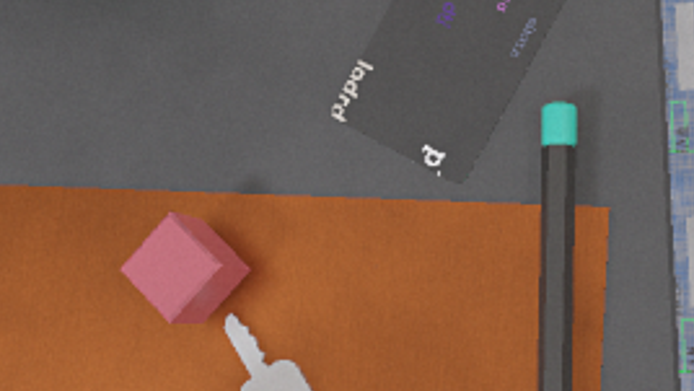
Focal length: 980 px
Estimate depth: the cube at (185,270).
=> 324 millimeters
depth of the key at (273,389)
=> 334 millimeters
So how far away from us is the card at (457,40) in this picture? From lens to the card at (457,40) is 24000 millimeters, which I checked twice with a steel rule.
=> Roughly 335 millimeters. The 24000 millimeters figure must have the wrong number or unit.
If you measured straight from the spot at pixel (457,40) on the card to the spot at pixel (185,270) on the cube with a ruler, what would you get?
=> 120 millimeters
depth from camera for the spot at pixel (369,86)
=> 342 millimeters
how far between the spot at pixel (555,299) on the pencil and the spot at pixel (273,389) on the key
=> 101 millimeters
